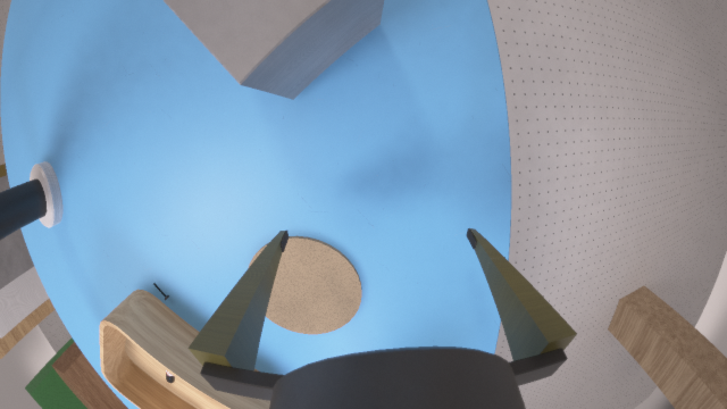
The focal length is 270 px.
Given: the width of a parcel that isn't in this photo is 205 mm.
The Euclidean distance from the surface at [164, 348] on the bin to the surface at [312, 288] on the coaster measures 175 mm.
